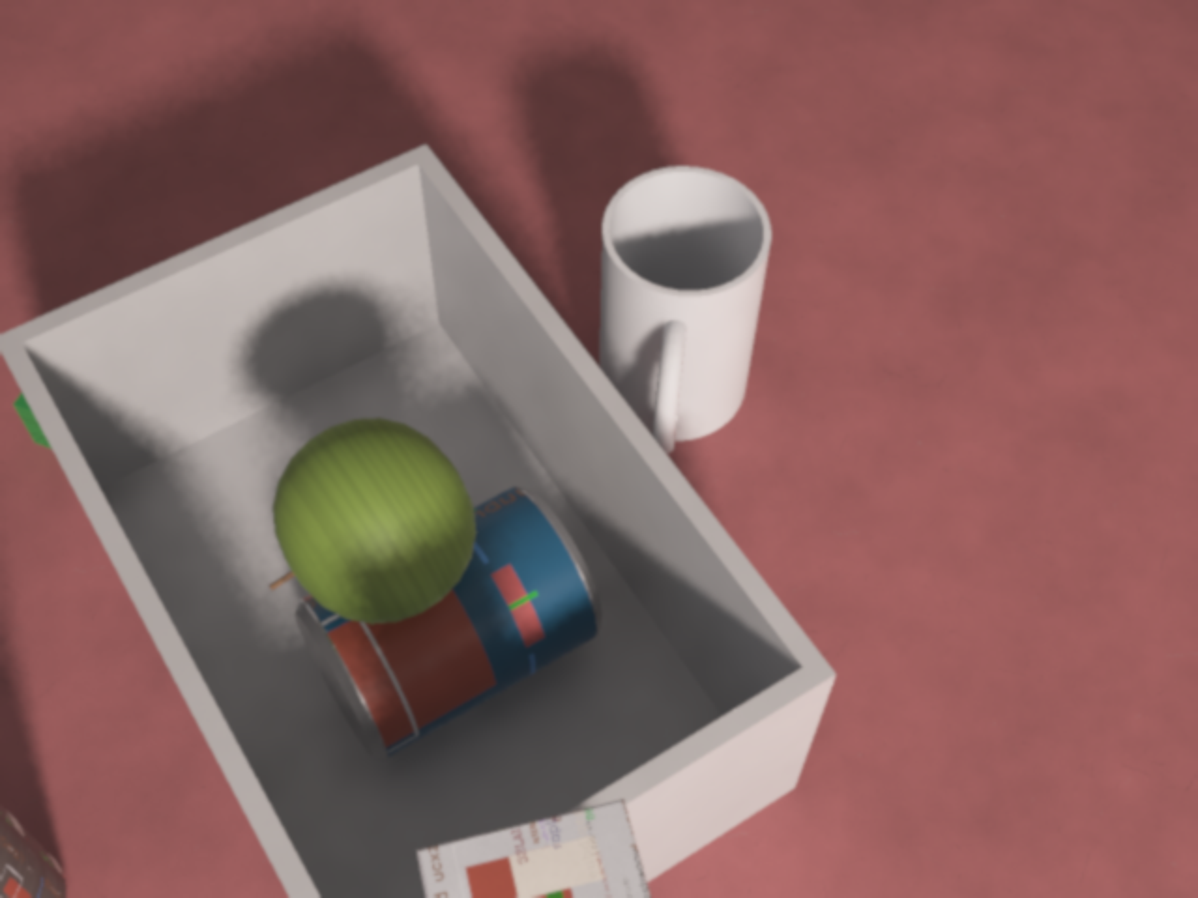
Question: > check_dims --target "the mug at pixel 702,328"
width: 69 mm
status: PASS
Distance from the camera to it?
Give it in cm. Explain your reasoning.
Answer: Physical size = 6.9 cm (as stated)
Endpoints: (602, 307), (757, 313)
Size in pixels = √((757 - 602)² + (313 - 307)²) = 155 px
Focal length ≈ 1520 px
Depth = focal length × physical size / size in pixels = 1520 × 6.9 / 155 = 67.7 cm
